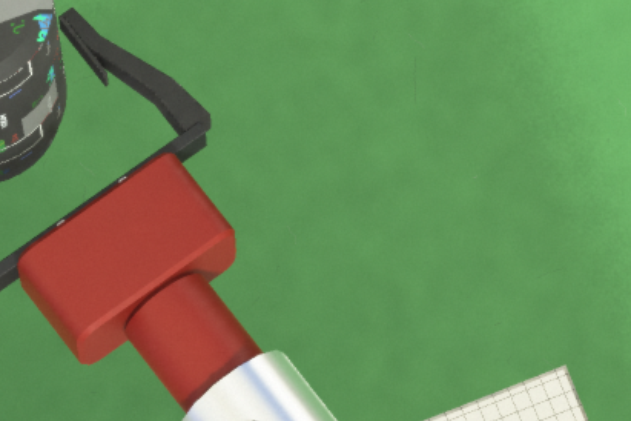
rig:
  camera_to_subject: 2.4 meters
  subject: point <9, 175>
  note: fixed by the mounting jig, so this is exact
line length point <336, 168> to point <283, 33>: 0.1 meters.
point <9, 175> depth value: 2.4 meters.
